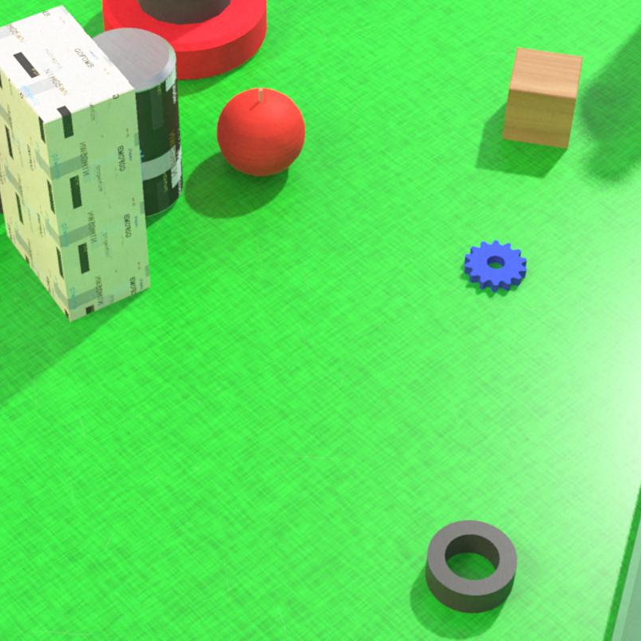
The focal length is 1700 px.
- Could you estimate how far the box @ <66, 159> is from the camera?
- The depth is 1029 mm.
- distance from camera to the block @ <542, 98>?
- 1221 mm, roughly.
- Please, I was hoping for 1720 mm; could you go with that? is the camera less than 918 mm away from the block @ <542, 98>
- No
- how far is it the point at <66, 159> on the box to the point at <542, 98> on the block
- Close to 372 mm.
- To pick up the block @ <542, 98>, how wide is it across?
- About 49 mm.
